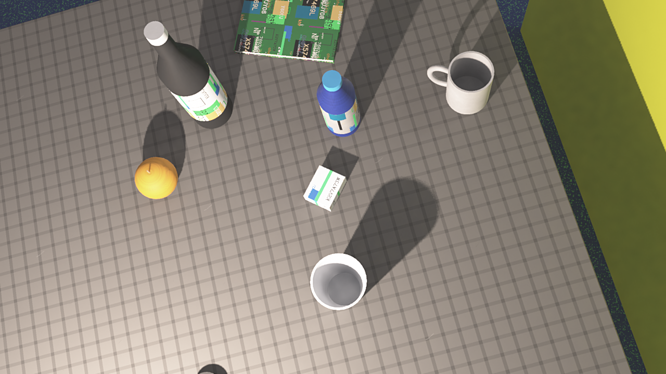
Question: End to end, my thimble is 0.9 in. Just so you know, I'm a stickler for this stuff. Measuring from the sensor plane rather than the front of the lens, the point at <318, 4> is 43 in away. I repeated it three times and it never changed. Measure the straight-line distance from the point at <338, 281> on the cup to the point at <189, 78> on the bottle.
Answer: 13 in

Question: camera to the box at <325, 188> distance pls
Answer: 39 in

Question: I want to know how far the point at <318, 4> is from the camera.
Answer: 43 in

